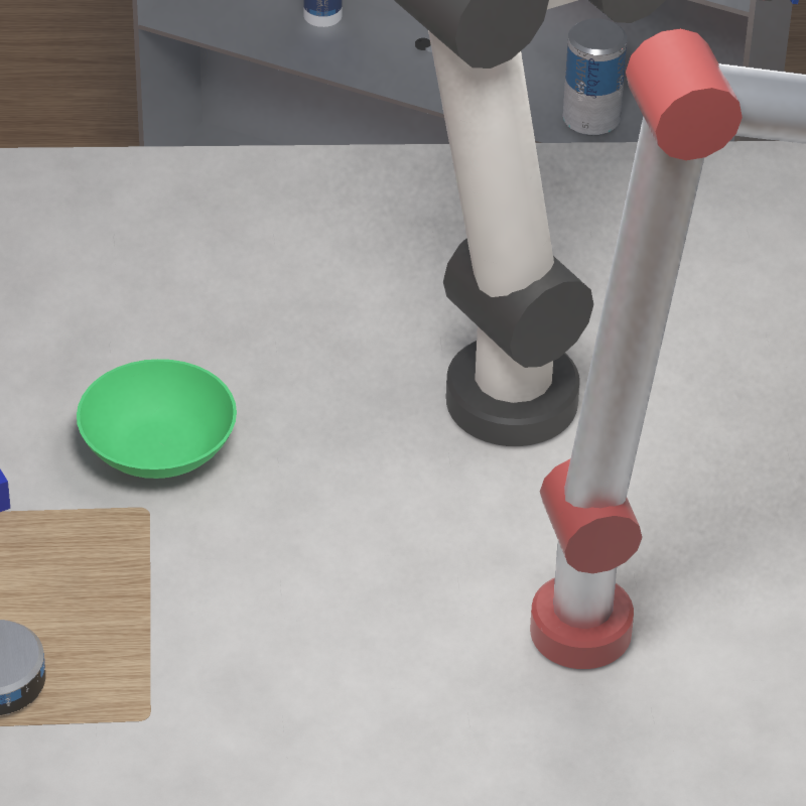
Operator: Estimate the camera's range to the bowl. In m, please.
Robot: Roughly 2.93 m
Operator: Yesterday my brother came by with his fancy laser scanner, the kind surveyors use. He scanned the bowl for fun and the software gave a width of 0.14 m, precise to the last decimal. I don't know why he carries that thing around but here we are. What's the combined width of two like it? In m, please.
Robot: 0.28 m
